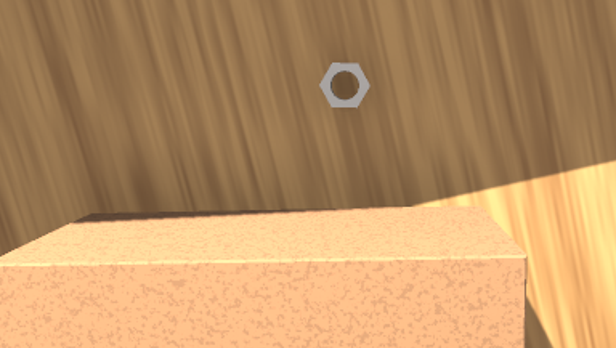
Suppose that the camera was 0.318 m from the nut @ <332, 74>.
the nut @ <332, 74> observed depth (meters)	0.318
